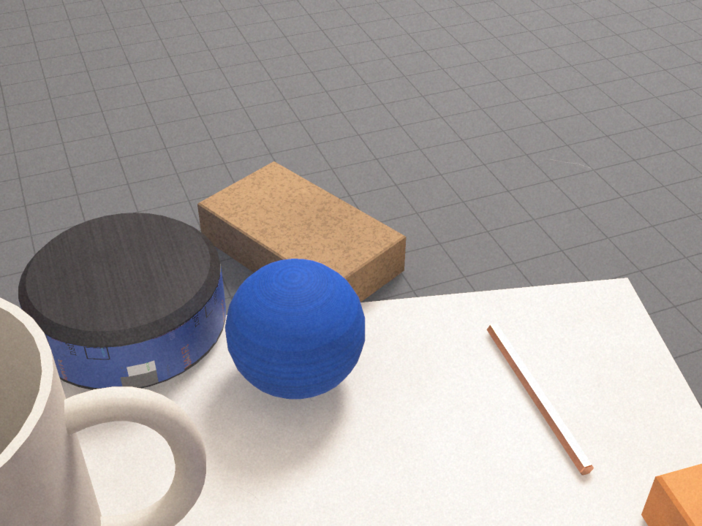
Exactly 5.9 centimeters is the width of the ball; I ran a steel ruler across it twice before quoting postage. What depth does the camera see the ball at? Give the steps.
Physical span ≈ 5.9 cm (given)
Edges: (225, 329), (365, 329)
Apparent span = 365 - 225 = 140 px
Focal length ≈ 900 px
Depth = focal length × physical span / apparent span = 900 × 5.9 / 140 = 37.9 cm
